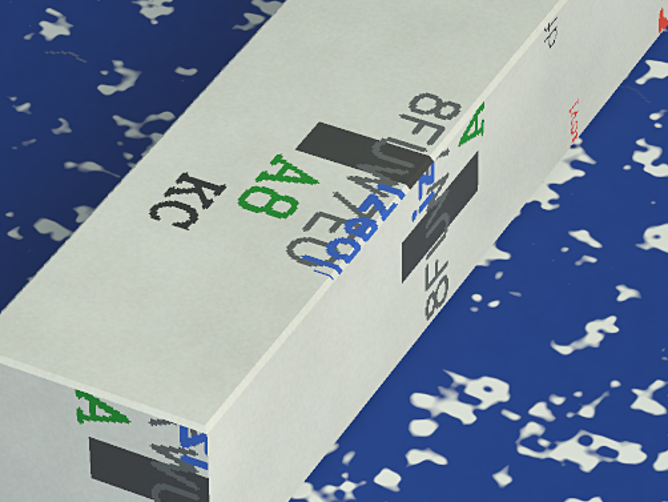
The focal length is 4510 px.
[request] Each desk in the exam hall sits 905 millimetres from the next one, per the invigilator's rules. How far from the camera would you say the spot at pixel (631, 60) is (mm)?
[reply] 797 millimetres
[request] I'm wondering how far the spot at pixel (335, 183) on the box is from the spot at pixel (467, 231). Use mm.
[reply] 37 millimetres
